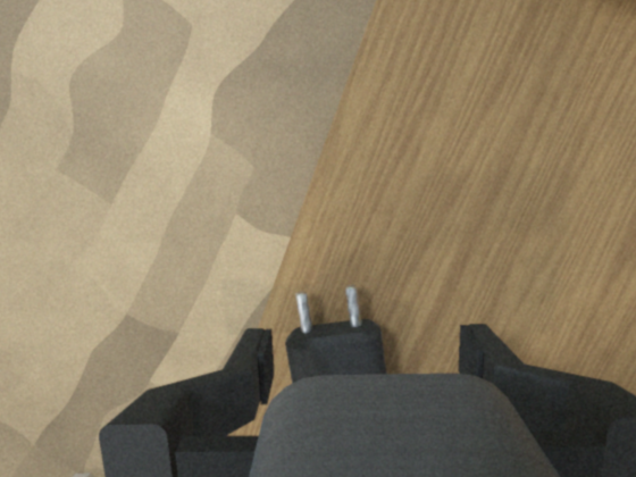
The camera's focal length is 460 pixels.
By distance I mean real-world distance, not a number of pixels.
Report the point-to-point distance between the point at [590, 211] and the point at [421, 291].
That's roughly 2.7 inches.

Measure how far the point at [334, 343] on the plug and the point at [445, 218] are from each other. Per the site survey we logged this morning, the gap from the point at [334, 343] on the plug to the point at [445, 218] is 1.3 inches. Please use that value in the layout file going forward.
It comes to 1.3 inches.

